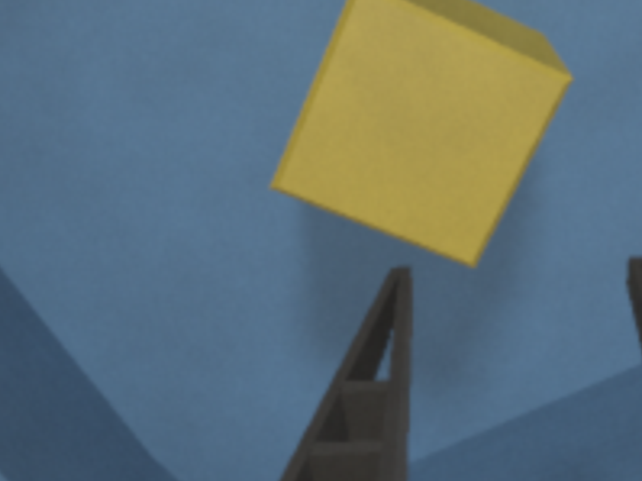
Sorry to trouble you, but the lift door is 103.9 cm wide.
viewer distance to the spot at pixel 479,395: 22.3 cm
